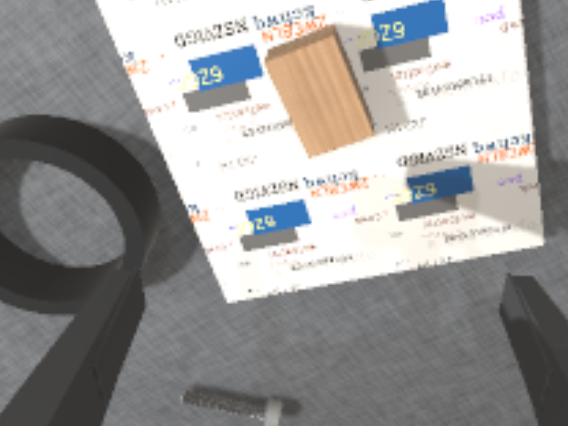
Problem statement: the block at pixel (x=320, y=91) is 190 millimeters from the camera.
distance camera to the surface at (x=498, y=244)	244 millimeters
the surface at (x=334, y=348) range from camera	307 millimeters
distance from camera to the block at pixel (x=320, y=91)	190 millimeters
